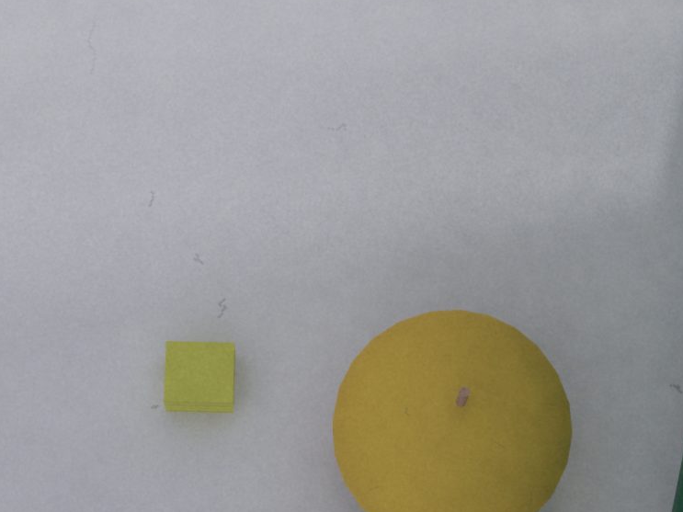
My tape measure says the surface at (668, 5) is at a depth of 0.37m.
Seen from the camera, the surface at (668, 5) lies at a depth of 0.37m.
